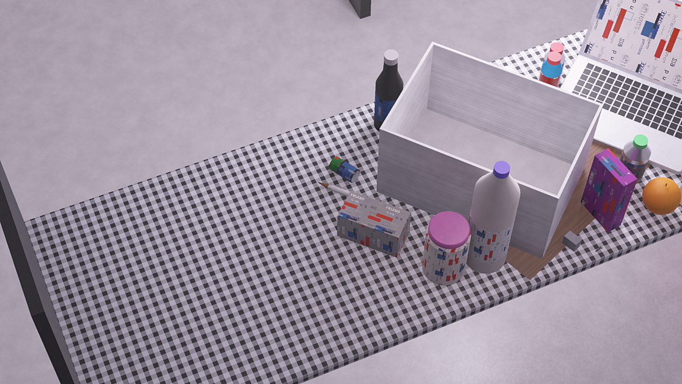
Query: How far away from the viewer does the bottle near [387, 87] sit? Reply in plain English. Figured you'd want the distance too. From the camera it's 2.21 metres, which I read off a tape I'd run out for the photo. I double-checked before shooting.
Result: The depth is 2.21 metres.
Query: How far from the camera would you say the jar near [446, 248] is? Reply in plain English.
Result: Depth: 2.02 metres.
